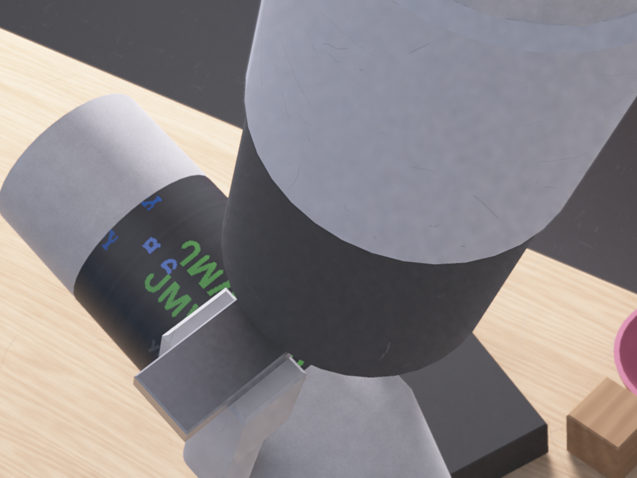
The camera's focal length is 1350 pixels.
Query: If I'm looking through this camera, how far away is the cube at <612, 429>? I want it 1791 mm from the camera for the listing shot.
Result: about 677 mm
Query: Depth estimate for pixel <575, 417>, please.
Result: about 685 mm
